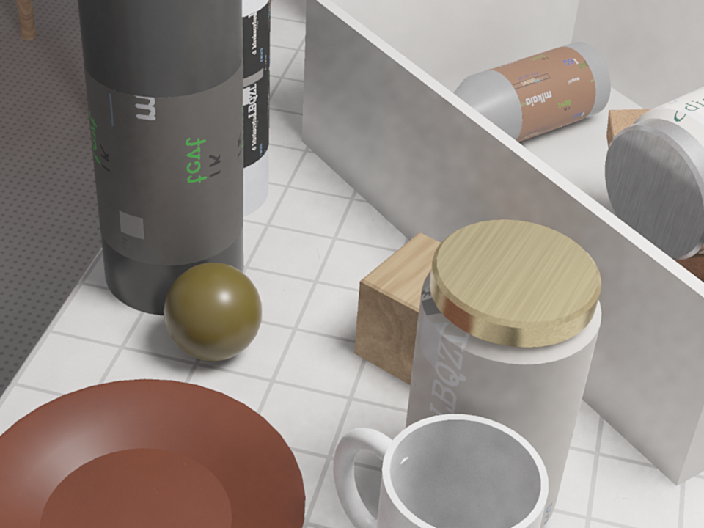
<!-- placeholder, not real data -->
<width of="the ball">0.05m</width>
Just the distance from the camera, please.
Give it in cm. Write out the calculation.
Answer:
Real size ≈ 5.5 cm
Edges: (164, 311), (262, 311)
Apparent size = 262 - 164 = 98 px
Focal length ≈ 1210 px
Distance from the camera = focal length × real size / apparent size = 1210 × 5.5 / 98 = 67.9 cm
